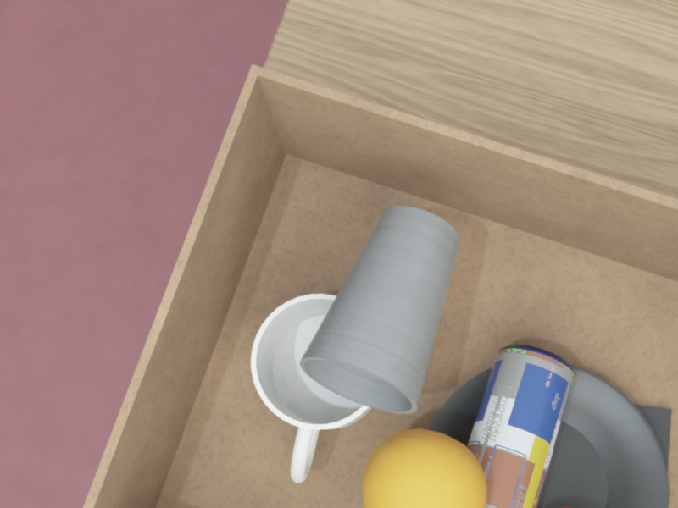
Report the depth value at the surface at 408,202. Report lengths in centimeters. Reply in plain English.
The camera is separated from the surface at 408,202 by 72.3 cm.
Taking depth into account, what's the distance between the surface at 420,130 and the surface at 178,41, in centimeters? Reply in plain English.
The direct distance between the surface at 420,130 and the surface at 178,41 works out to 118.6 cm.
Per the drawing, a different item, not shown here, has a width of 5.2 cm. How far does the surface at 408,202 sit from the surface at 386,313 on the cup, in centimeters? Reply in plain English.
As the crow flies, the surface at 386,313 on the cup to the surface at 408,202 is 19.3 cm.
